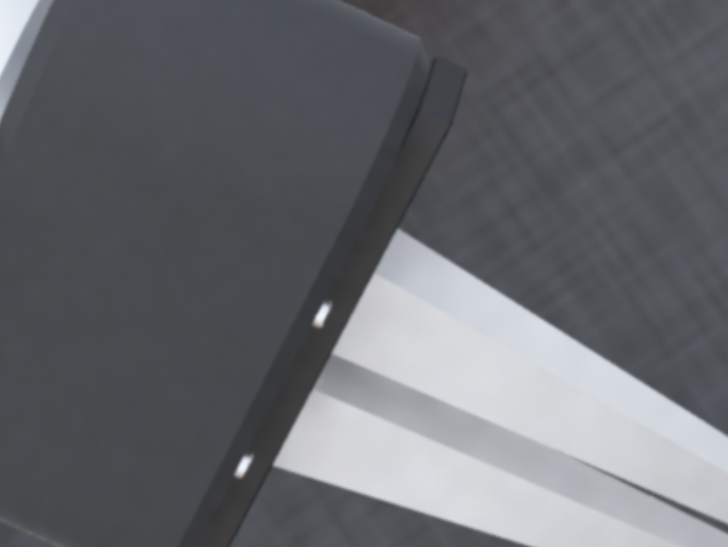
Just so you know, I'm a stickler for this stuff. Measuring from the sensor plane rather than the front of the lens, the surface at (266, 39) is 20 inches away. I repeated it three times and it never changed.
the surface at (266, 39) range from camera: 20 inches
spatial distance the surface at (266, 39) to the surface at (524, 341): 2.7 inches
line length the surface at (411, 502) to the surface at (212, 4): 3.8 inches
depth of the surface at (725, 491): 21.4 inches
